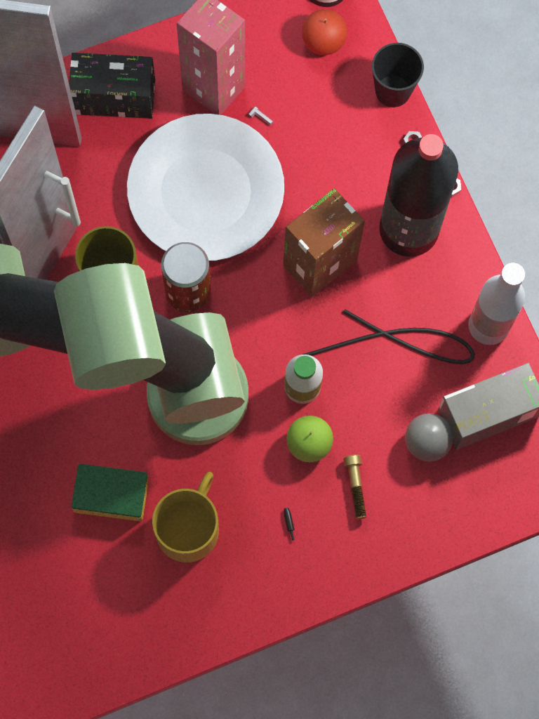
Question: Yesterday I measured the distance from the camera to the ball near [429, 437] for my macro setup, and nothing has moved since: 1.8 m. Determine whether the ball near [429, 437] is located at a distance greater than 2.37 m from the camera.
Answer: Nope.

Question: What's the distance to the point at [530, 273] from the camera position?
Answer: 2.43 m.

